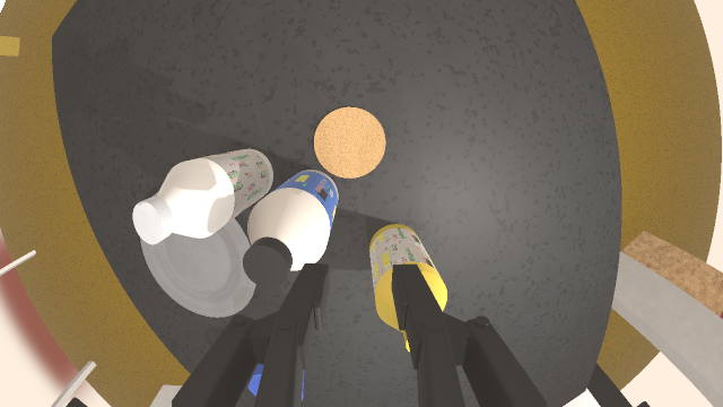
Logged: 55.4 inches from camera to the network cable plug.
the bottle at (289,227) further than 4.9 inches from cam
Yes.
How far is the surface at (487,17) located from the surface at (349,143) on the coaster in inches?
10.3 inches.
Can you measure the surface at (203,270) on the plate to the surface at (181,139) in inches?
7.9 inches.
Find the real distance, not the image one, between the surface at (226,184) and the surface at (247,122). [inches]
5.5 inches.
